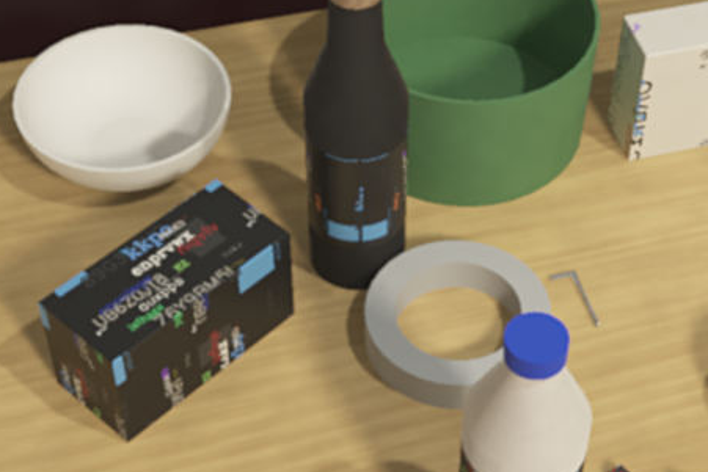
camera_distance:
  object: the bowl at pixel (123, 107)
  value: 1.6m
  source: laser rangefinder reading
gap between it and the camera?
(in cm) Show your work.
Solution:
Distance from the camera ≈ 160.0 cm (your figure)
So the depth is 160.0 cm.
